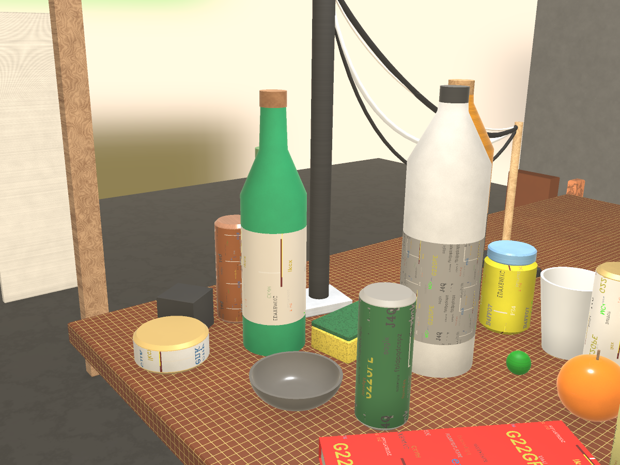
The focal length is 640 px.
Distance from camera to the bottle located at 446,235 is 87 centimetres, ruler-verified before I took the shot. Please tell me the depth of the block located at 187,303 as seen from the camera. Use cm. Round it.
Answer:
The depth is 102 centimetres.
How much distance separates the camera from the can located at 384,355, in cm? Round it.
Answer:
The camera is 77 centimetres from the can located at 384,355.
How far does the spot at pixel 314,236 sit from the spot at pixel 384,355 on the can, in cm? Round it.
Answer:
I get 39 centimetres.
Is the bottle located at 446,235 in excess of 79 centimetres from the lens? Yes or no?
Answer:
Yes
